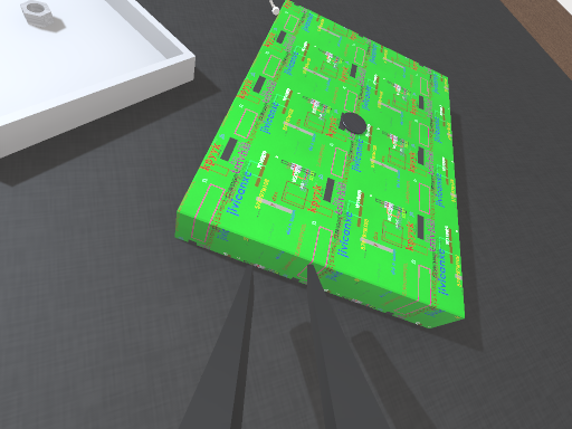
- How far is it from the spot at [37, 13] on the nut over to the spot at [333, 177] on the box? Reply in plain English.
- Measured point to point, the spot at [37, 13] on the nut and the spot at [333, 177] on the box are 23.3 centimetres apart.
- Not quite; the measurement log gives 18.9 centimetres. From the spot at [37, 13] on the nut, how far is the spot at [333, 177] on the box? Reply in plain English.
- In the real scene, the spot at [37, 13] on the nut and the spot at [333, 177] on the box are separated by 18.9 centimetres, point to point.
